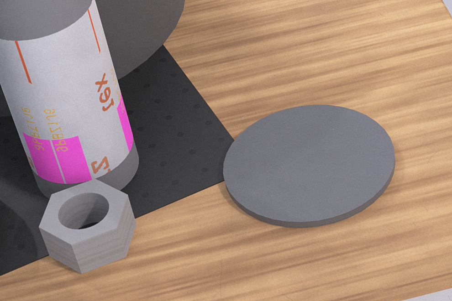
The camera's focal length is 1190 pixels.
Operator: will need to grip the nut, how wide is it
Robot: Close to 0.044 meters.
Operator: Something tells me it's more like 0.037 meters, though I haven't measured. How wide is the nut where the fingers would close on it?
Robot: Something like 0.044 meters.
